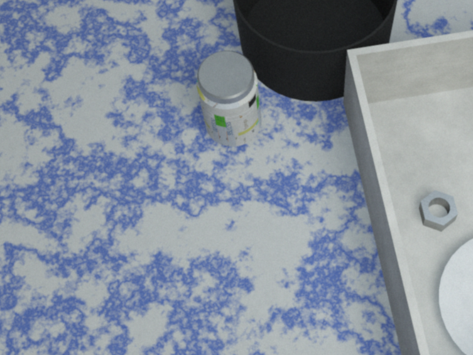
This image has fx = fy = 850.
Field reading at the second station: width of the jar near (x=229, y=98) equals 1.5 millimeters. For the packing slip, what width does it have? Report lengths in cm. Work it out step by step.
1.5 millimeters can't be right, so I'll go by the picture.
Depth ≈ 95.9 cm
Edge pixels: (200, 101), (258, 95)
Size in pixels = √((258 − 200)² + (101 − 95)²) = 58 px
Actual size = depth × size in pixels / focal length = 95.9 × 58 / 850 = 6.5 cm
